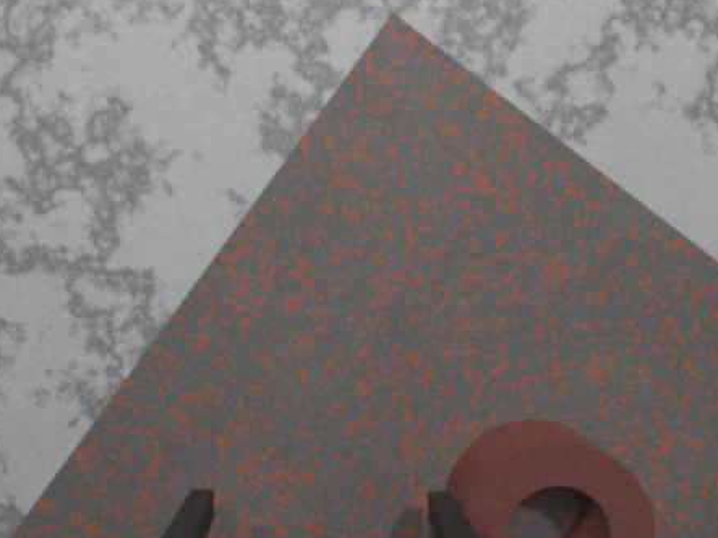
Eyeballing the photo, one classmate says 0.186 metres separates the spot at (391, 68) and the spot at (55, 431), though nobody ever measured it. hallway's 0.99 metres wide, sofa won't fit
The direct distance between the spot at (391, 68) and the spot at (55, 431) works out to 0.166 metres.
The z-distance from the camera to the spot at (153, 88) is 0.157 metres.
